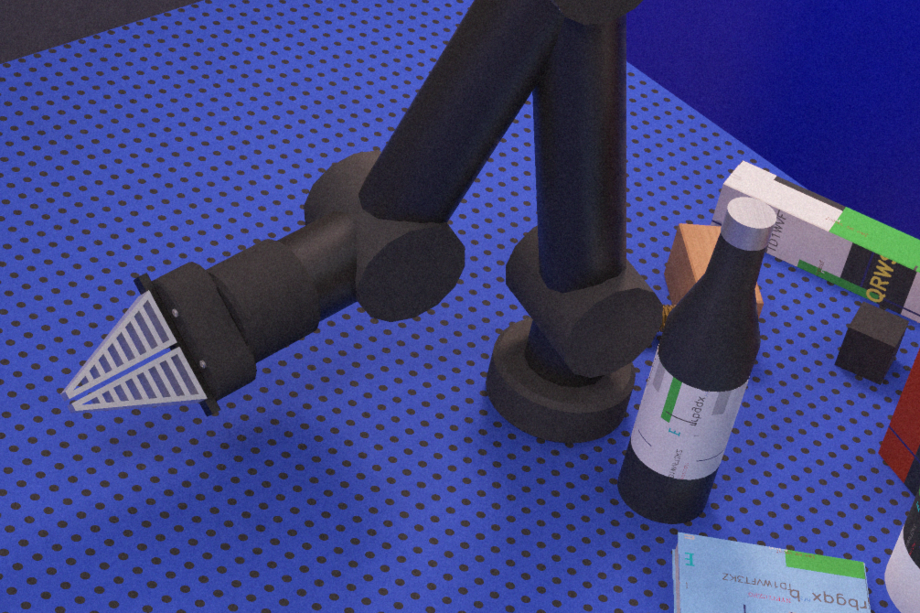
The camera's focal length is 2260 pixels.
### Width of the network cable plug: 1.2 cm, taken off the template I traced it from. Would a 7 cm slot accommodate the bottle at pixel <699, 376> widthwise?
Yes

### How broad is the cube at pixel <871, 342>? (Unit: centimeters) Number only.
4

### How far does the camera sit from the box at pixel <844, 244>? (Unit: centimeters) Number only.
168

